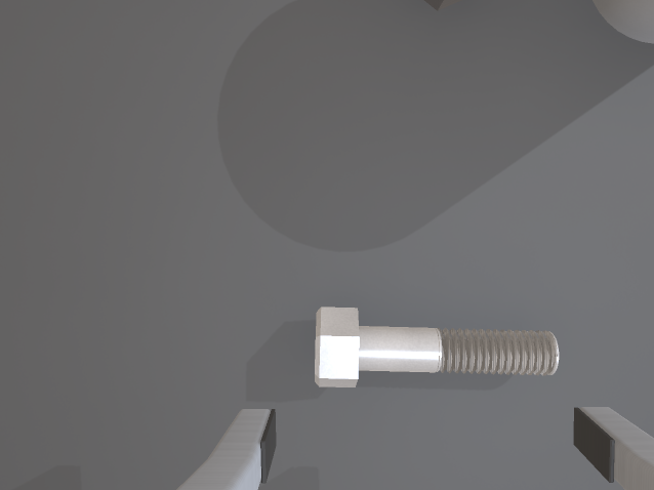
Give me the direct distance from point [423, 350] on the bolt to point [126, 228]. 0.12 metres.
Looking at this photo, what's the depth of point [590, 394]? 0.21 metres.
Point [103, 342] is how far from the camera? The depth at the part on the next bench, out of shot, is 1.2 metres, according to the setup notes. 0.21 metres.
